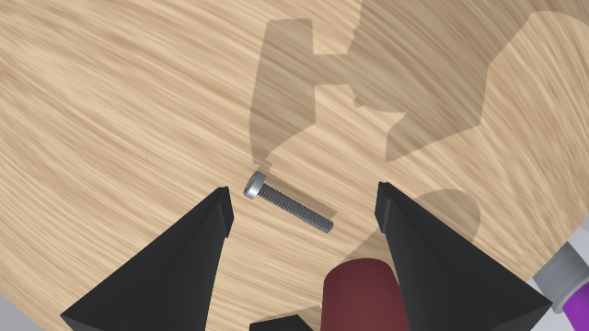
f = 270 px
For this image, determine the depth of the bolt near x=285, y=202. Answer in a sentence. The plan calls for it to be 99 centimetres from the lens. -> The depth of the bolt near x=285, y=202 is 14.5 centimetres.
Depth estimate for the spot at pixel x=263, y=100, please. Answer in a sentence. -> The camera is separated from the spot at pixel x=263, y=100 by 13 centimetres.
